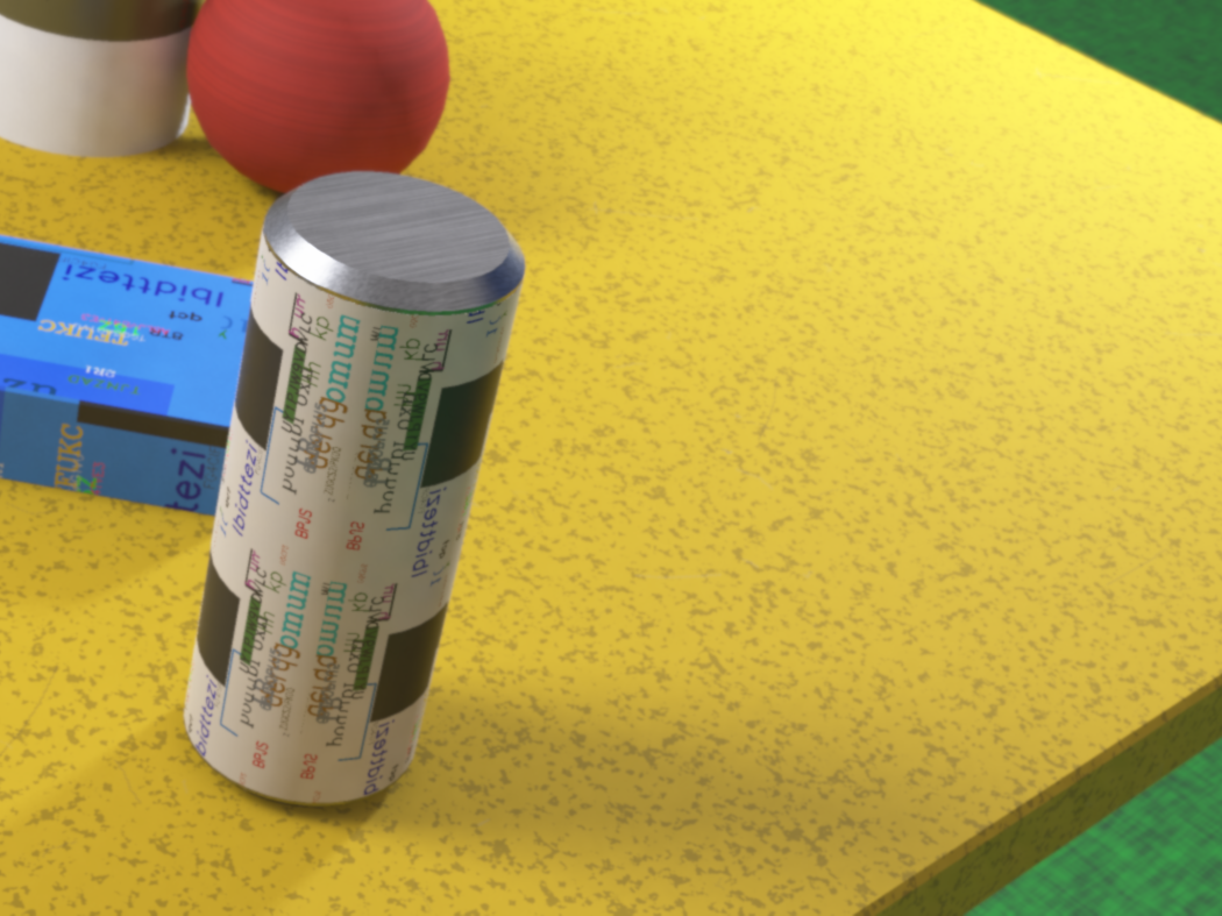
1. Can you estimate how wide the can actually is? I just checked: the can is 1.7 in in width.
The answer is 1.7 in.
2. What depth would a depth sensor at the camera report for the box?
The depth is 20.7 in.
